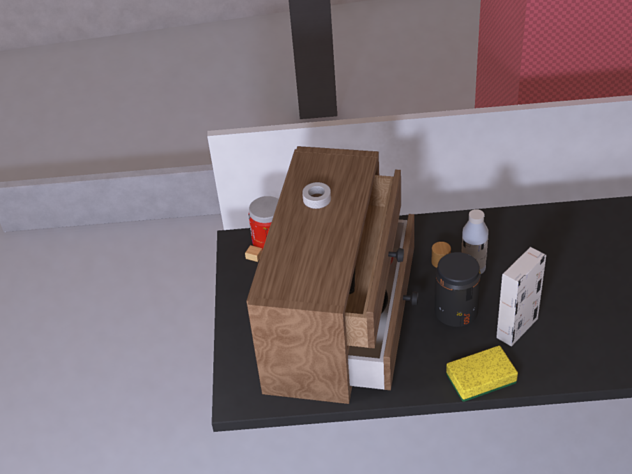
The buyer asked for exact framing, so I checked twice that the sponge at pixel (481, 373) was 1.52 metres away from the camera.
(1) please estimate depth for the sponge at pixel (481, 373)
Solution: 1.52 metres
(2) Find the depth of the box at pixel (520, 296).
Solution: Roughly 1.52 metres
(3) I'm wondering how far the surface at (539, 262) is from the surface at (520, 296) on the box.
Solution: Roughly 0.06 metres
